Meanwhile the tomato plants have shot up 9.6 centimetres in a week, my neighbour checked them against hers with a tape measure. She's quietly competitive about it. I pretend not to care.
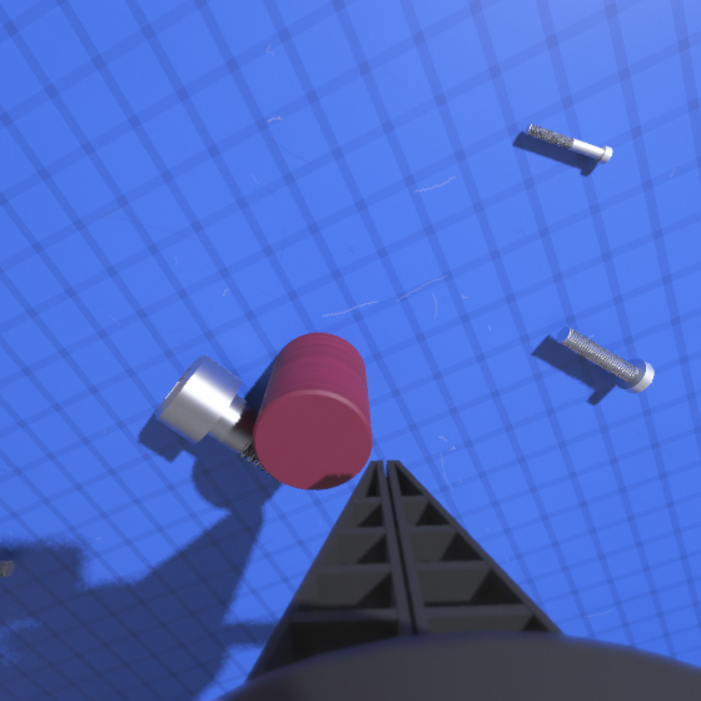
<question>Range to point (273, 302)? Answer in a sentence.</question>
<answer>Measured from the camera, point (273, 302) is 14.9 centimetres away.</answer>
